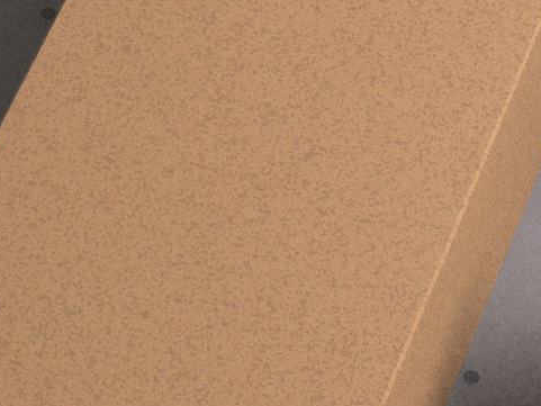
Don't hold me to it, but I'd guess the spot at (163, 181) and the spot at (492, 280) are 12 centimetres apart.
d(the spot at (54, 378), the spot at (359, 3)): 11.6 centimetres
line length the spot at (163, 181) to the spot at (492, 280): 10.3 centimetres
